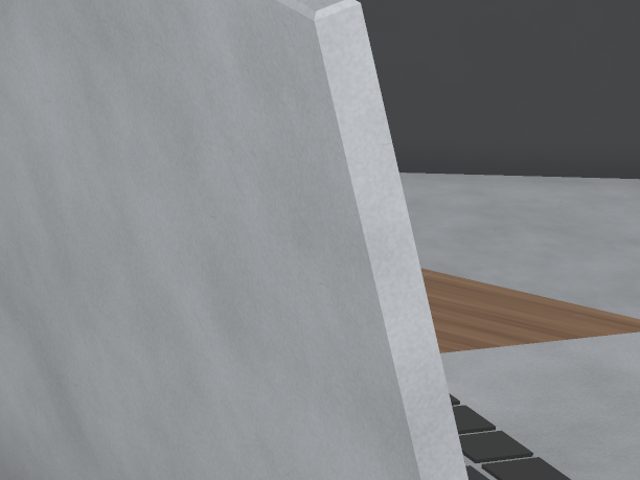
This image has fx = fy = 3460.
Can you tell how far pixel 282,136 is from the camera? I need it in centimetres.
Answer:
54.9
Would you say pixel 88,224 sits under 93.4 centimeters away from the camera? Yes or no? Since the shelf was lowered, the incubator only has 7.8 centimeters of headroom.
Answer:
Yes.
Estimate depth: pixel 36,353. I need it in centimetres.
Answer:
74.4
